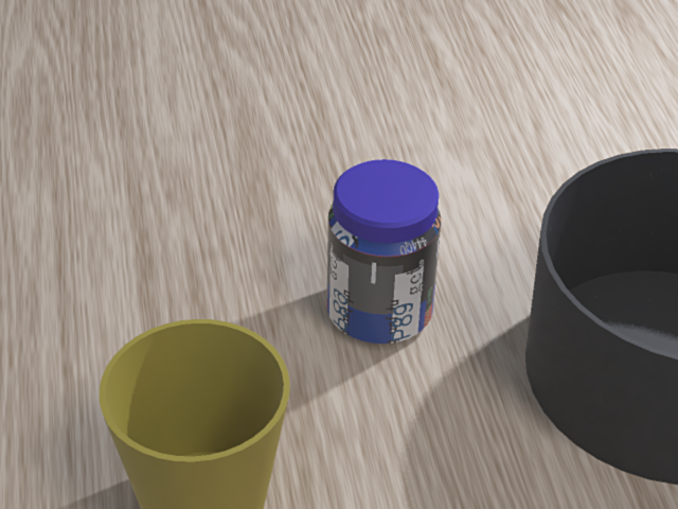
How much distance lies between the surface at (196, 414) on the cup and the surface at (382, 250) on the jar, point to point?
Around 5.2 in.

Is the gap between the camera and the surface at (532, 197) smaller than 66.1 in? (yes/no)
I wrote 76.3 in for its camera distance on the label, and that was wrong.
Yes.

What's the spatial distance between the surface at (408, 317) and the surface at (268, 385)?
Around 5 in.

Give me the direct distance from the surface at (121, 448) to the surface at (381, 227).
Around 7.4 in.

